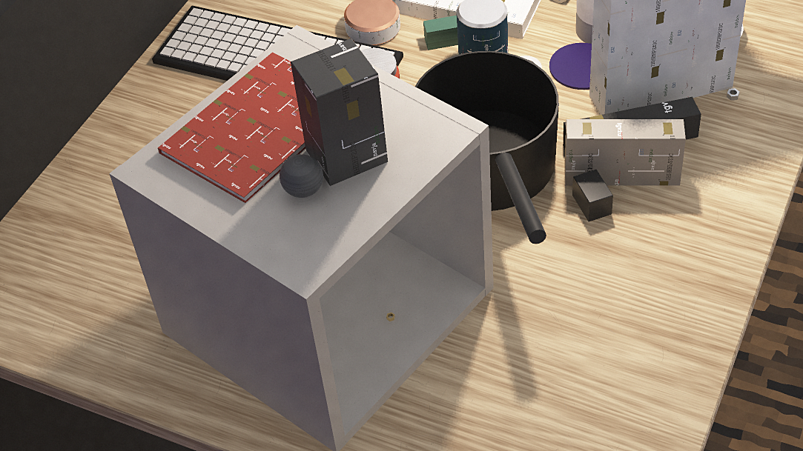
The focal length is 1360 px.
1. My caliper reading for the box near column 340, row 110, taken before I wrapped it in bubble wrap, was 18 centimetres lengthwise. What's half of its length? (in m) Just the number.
0.09
